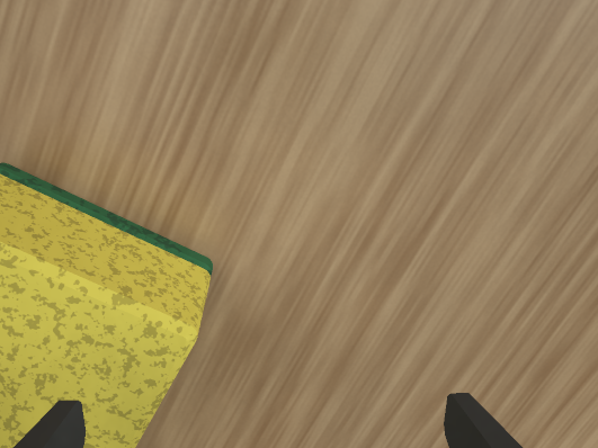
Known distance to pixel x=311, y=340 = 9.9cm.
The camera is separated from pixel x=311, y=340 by 9.9cm.
